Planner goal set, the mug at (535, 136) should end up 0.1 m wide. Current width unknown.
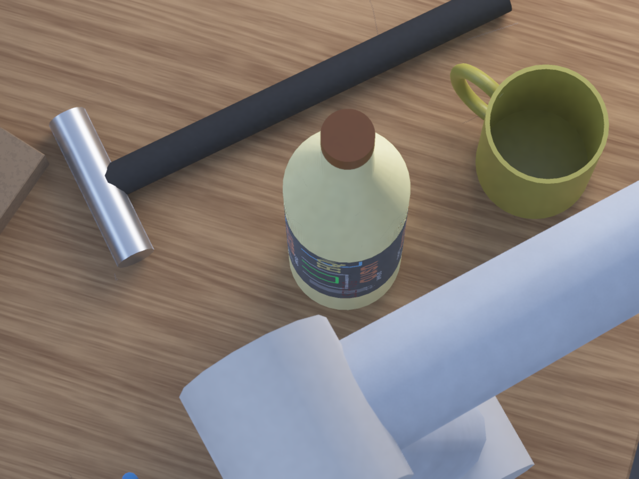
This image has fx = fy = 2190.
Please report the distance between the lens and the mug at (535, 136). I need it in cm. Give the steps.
True span ≈ 9.2 cm
Endpoints: (477, 148), (606, 111)
Span in the image = √((606 - 477)² + (148 - 111)²) = 134 px
Depth = focal length × true span / span in the image = 2190 × 9.2 / 134 = 150.4 cm
